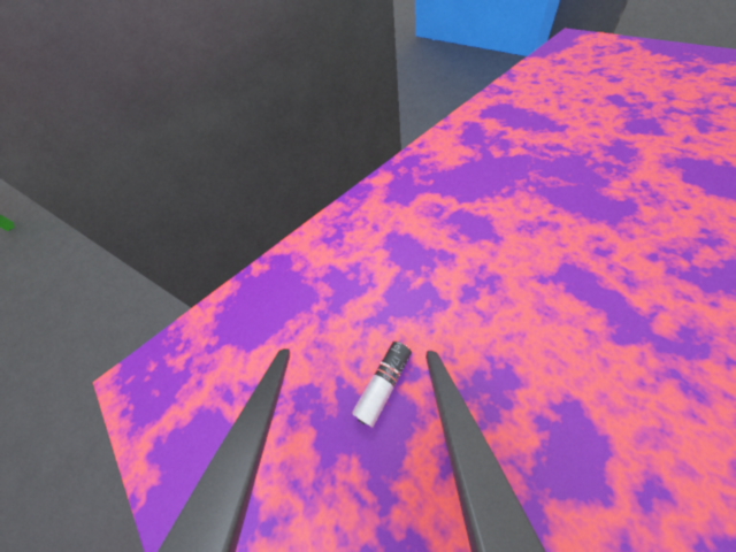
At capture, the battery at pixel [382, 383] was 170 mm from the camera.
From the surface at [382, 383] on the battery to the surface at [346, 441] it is 40 mm.
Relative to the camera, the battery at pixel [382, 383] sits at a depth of 170 mm.
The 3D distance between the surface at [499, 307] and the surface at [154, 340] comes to 267 mm.
